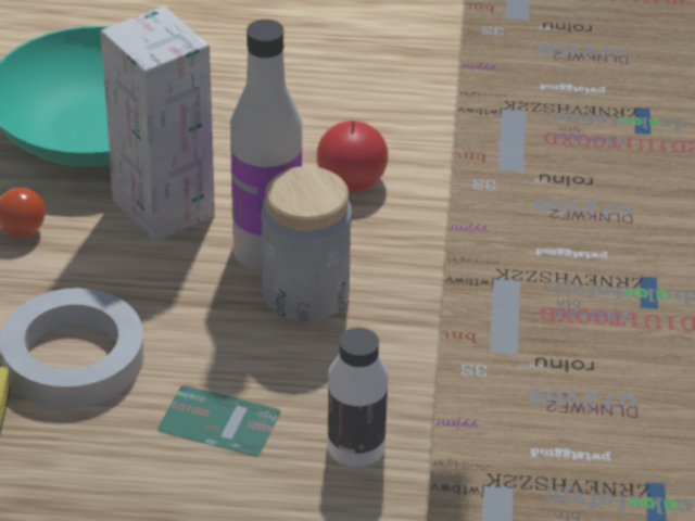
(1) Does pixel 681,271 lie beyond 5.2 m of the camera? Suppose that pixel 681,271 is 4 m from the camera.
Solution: no
